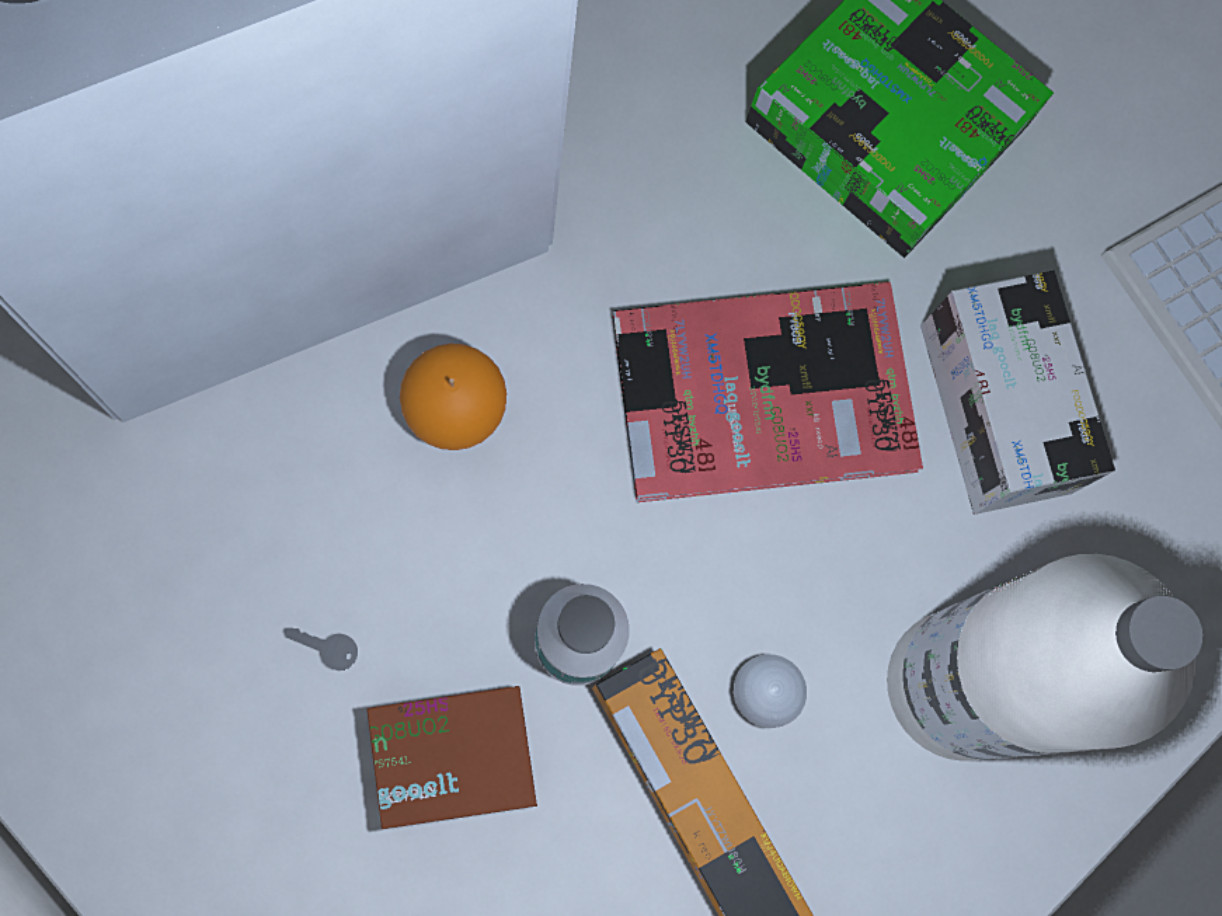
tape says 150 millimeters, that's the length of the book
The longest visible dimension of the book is 150 millimeters.
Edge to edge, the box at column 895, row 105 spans 116 millimeters.
